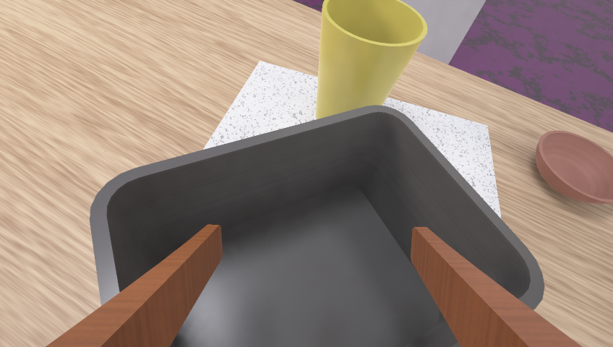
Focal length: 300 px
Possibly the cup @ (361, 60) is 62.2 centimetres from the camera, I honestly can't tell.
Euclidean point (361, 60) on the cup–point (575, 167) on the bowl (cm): 25.2
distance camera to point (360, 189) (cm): 24.4
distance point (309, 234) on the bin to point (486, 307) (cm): 14.9
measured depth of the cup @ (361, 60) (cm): 20.6
